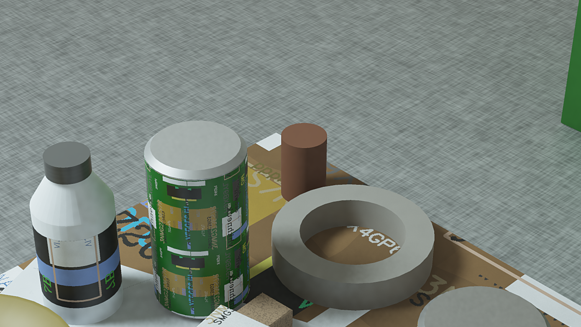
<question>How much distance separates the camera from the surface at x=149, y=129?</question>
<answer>94.1 inches</answer>
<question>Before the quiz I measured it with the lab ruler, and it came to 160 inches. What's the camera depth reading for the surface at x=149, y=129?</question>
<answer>160 inches</answer>
